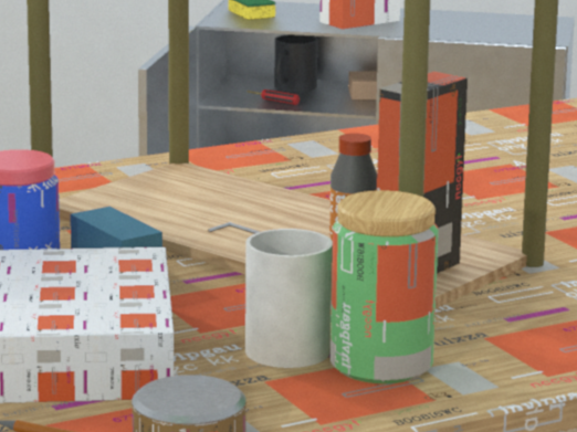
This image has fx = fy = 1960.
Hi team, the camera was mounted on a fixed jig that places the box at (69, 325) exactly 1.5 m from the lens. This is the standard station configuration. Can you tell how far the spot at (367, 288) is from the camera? About 1.51 m
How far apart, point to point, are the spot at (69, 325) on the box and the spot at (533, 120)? About 0.5 m
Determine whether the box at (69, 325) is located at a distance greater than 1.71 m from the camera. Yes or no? No
